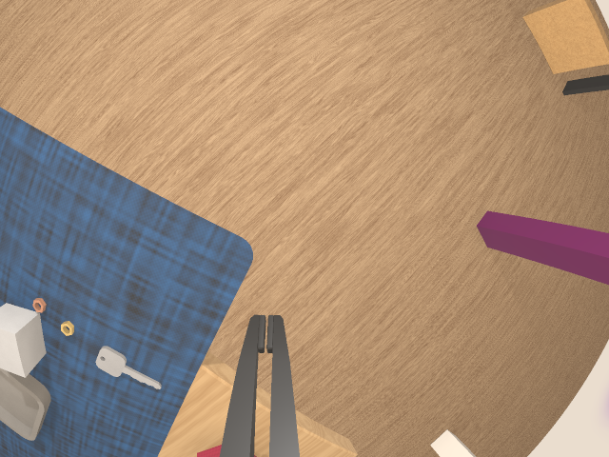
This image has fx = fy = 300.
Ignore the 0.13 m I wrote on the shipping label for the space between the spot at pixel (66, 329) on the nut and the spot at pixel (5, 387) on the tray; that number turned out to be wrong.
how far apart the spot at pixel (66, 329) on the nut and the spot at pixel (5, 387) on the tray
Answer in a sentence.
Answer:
The 3D distance between the spot at pixel (66, 329) on the nut and the spot at pixel (5, 387) on the tray comes to 0.123 m.
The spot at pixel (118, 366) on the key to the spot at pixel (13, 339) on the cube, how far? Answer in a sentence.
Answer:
The straight-line distance between the spot at pixel (118, 366) on the key and the spot at pixel (13, 339) on the cube is 0.082 m.
